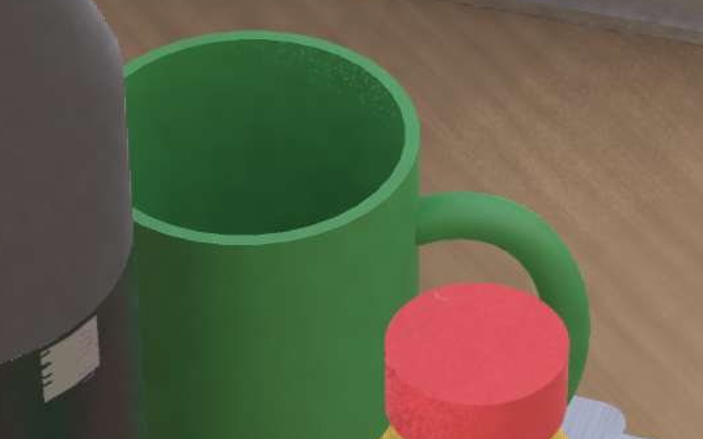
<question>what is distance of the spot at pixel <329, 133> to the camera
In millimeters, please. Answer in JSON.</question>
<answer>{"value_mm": 781}</answer>
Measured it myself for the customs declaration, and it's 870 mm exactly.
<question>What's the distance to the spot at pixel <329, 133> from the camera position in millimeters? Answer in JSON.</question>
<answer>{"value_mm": 870}</answer>
